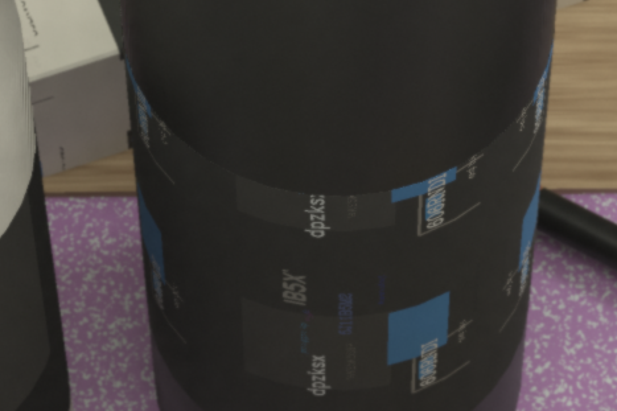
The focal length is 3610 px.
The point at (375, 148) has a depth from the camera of 27 in.
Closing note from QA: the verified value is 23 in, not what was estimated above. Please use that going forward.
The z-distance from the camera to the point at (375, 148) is 23 in.
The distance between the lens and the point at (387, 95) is 22 in.
